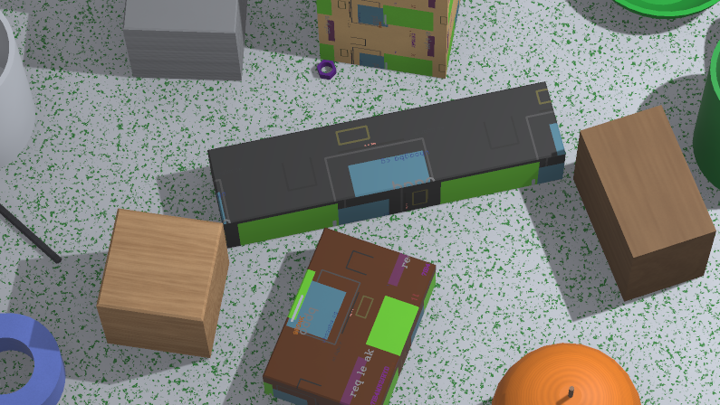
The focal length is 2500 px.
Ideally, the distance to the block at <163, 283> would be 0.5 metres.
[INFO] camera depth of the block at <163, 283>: 1.3 metres.
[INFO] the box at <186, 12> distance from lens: 1.4 metres.
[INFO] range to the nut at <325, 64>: 1.4 metres.
